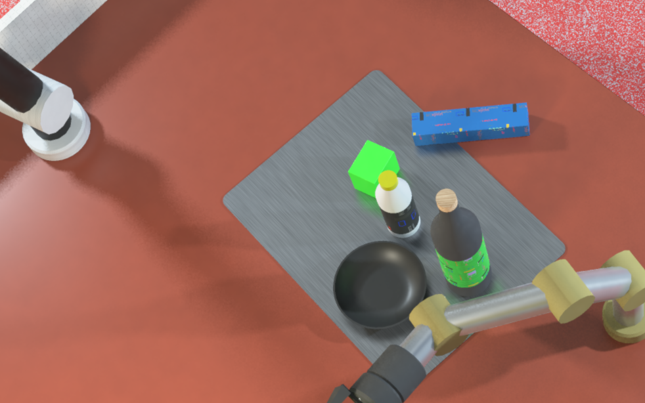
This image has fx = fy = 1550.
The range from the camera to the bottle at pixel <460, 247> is 2.32m.
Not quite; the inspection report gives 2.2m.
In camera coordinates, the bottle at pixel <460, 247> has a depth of 2.2m.
